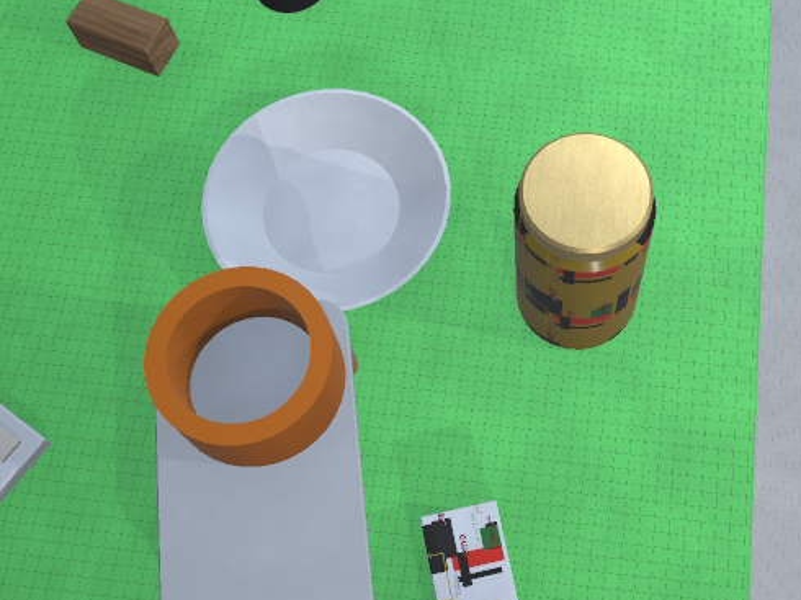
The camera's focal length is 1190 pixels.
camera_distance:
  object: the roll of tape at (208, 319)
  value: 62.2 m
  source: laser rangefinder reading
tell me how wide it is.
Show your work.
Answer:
62.2 m can't be right, so I'll go by the picture.
Distance ~ 62.2 cm
Endpoints: (159, 410), (328, 325)
Size in the image = sqrt((328 - 159)**2 + (410 - 325)**2) = 189 px
True size = distance * size in the image / focal length = 62.2 * 189 / 1190 = 9.9 cm
